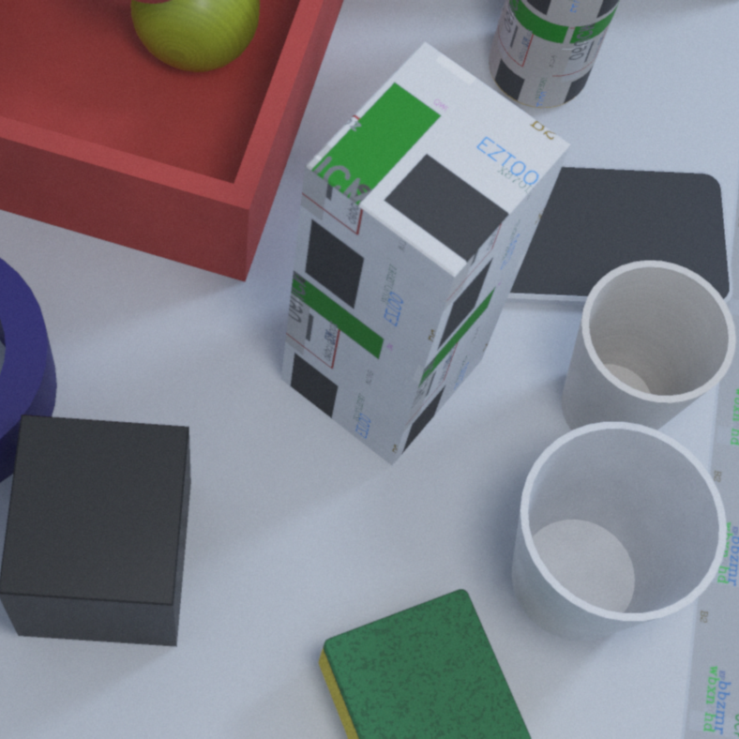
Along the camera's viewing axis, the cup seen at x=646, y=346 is 0.74 m out.
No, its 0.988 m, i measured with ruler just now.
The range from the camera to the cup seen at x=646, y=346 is 0.988 m.
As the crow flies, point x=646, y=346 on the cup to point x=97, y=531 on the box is 0.366 m.
